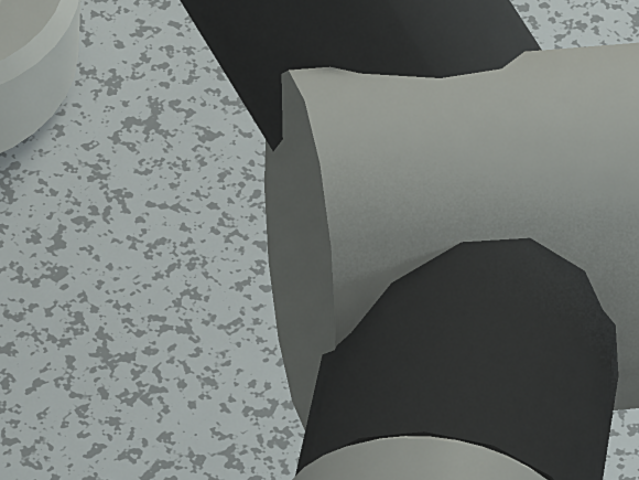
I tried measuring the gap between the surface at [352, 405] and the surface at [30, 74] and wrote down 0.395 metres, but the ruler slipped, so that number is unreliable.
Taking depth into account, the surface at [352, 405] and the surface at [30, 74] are 0.336 metres apart.
